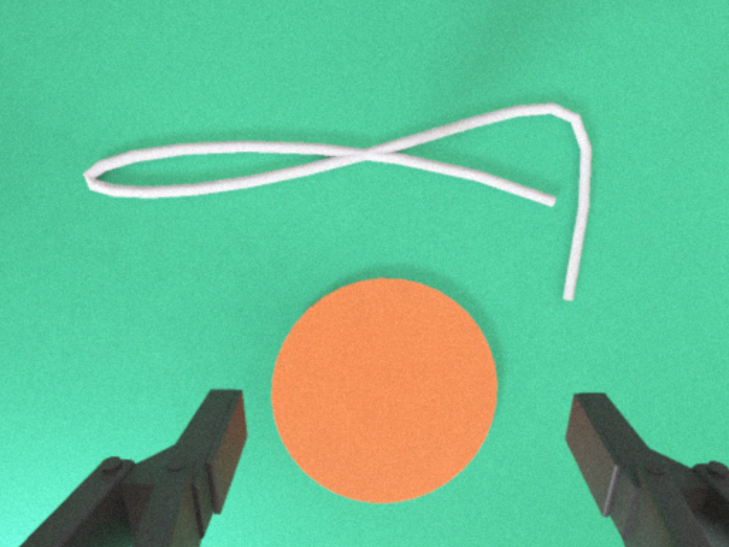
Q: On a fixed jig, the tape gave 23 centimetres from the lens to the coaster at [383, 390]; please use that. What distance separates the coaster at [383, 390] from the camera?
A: 23 centimetres
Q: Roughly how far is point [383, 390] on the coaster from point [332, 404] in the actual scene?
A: 2.3 centimetres
